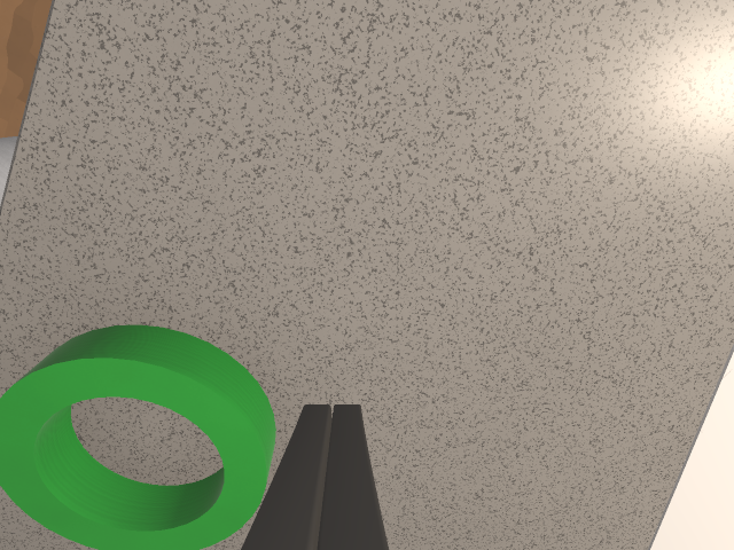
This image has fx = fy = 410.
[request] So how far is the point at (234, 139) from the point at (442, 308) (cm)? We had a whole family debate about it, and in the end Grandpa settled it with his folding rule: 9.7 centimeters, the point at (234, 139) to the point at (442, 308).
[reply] 9.7 centimeters
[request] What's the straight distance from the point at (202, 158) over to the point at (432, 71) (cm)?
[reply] About 8 centimeters
